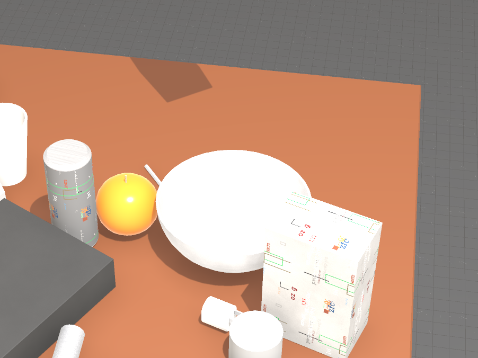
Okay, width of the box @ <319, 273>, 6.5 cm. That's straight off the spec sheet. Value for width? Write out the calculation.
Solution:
True size ≈ 6.5 cm, as given
So the width is 6.5 cm.
